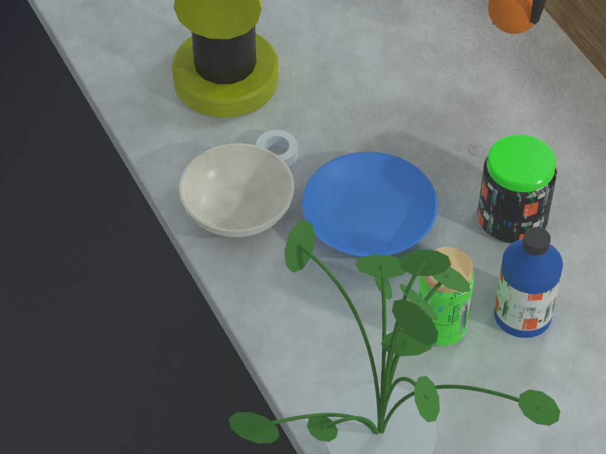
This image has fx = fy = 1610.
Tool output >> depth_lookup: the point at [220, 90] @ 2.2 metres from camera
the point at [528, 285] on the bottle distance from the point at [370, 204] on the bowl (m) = 0.29
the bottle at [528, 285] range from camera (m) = 1.91
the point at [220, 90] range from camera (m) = 2.2
